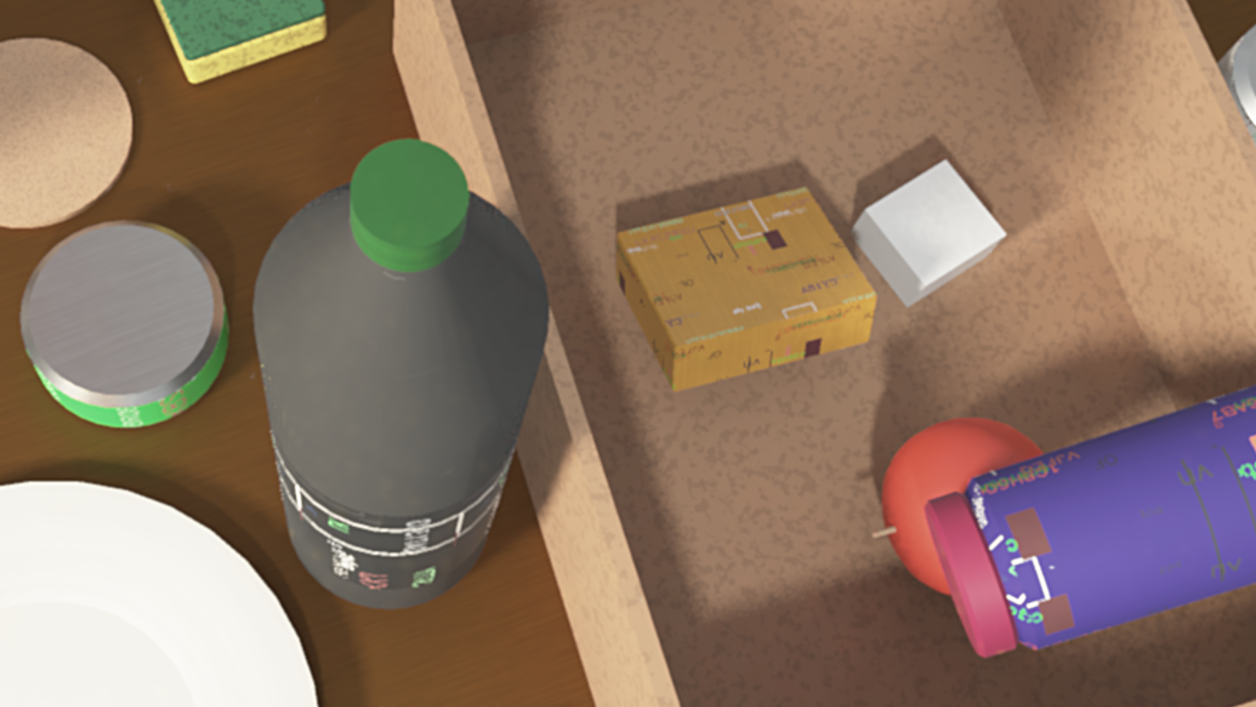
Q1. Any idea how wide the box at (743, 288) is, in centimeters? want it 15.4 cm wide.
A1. 9.6

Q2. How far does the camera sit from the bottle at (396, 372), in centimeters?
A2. 45.4

